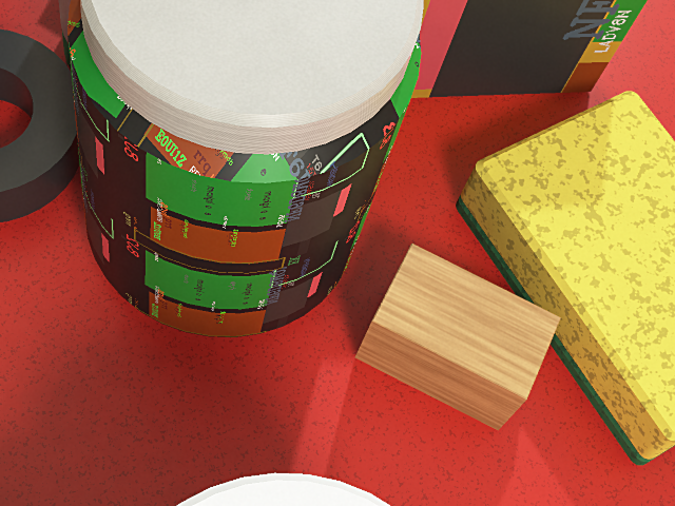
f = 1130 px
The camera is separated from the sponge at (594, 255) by 34.7 centimetres.
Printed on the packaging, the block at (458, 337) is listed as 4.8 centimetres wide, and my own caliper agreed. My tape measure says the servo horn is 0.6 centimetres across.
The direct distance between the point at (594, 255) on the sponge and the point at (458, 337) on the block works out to 5.3 centimetres.
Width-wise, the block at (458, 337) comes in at 4.8 centimetres.
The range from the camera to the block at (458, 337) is 31.9 centimetres.
